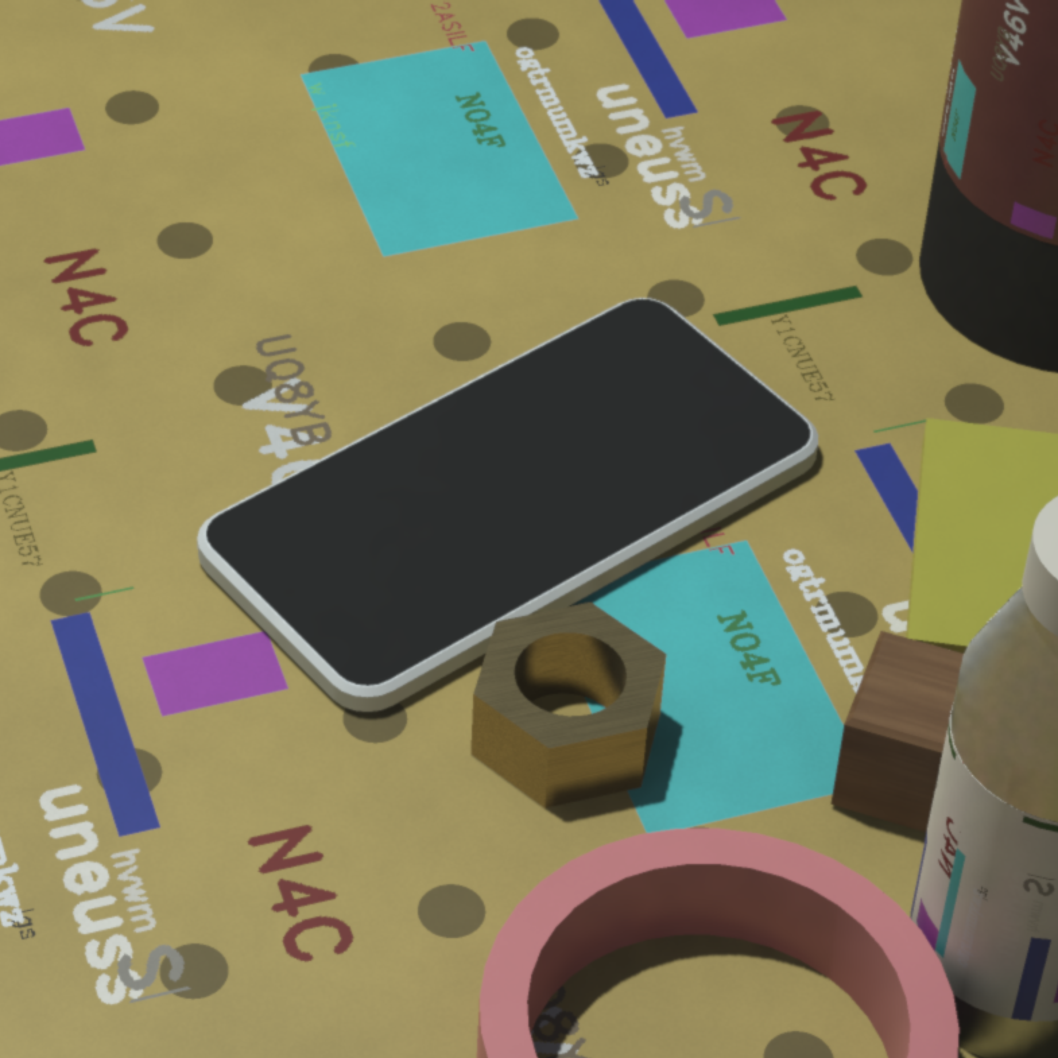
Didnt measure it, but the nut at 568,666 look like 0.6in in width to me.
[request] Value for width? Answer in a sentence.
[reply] That'd be about 1.6in.
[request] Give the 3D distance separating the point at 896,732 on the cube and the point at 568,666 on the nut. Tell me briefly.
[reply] Close to 3.1in.
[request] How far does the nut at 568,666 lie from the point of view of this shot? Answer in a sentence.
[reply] I'd estimate 29.5in.
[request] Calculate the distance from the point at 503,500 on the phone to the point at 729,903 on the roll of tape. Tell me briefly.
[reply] About 5.1in.
